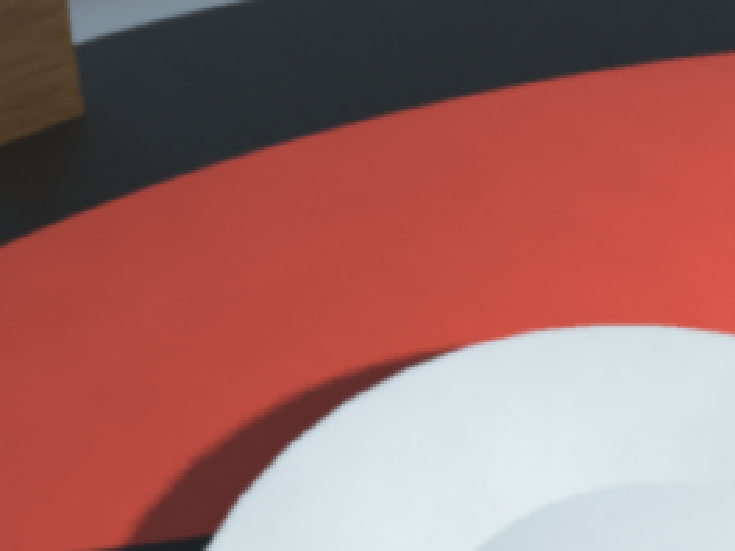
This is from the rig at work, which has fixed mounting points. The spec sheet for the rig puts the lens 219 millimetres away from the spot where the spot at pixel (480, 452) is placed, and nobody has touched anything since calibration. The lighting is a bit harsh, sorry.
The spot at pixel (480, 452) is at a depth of 219 millimetres.
